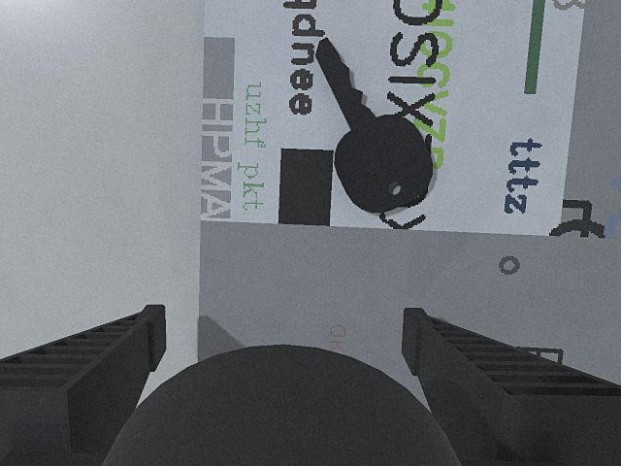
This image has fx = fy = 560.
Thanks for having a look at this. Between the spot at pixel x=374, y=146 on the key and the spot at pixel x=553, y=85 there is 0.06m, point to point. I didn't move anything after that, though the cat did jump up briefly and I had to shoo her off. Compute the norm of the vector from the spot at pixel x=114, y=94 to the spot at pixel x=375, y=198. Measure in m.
0.094
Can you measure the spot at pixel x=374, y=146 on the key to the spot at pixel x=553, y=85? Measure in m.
0.06
